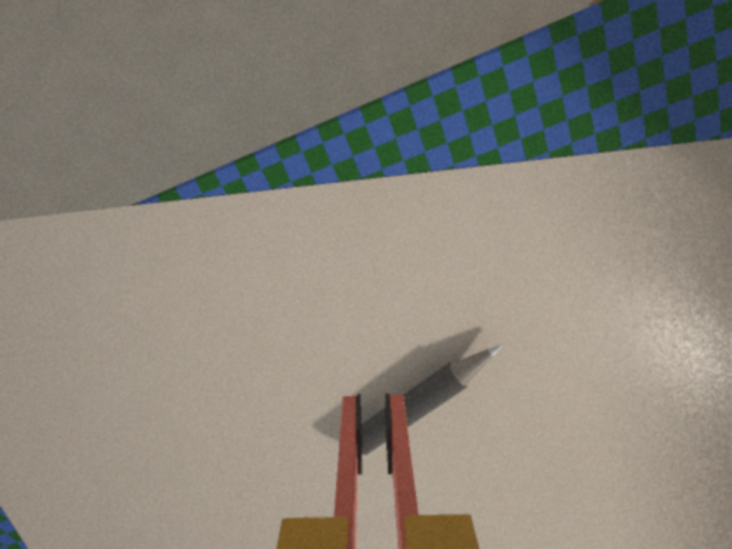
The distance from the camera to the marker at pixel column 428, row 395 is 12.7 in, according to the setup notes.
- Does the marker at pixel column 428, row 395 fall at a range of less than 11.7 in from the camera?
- Nope
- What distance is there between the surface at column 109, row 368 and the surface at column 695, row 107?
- ~18.6 in
